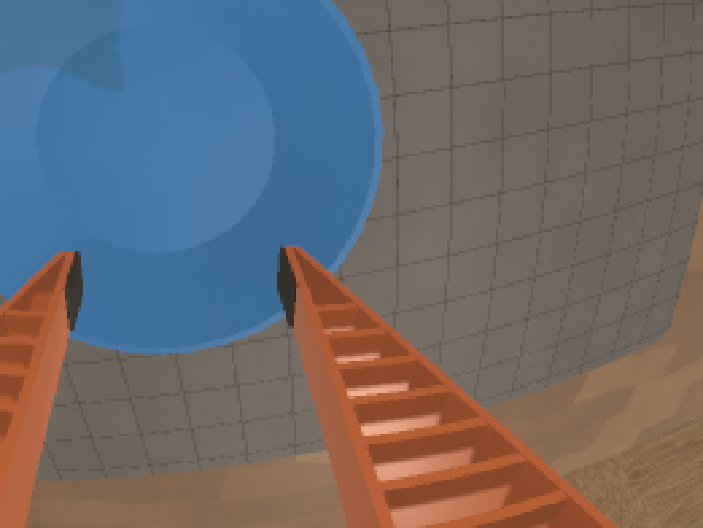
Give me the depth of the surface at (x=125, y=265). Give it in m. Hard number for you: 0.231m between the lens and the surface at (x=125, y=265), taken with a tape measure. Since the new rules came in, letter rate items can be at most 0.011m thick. 0.231
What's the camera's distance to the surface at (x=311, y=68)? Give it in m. 0.205
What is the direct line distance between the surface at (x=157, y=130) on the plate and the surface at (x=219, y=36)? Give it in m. 0.045
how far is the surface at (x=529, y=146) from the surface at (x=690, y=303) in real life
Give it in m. 0.231
